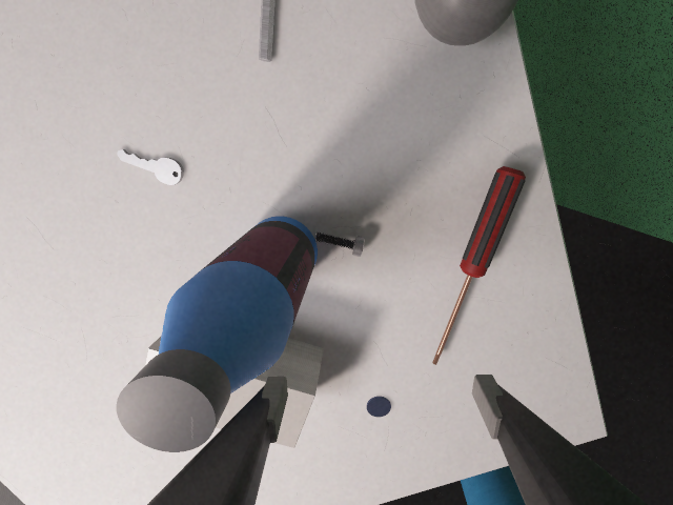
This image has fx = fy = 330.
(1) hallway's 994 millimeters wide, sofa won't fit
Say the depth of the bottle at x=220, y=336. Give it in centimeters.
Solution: about 12.6 centimeters
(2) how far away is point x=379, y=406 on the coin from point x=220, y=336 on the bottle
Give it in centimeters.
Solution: about 22.1 centimeters
